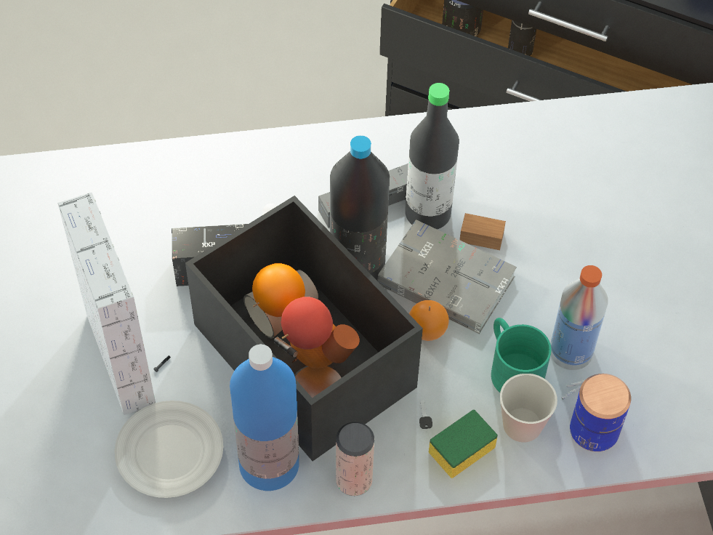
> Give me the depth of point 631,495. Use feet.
About 9.8 feet.
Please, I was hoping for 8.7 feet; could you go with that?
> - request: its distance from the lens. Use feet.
About 9.8 feet.
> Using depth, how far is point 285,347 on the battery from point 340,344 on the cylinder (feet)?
About 0.3 feet.
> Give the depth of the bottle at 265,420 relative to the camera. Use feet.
About 6.3 feet.
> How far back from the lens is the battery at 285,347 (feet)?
About 7 feet.
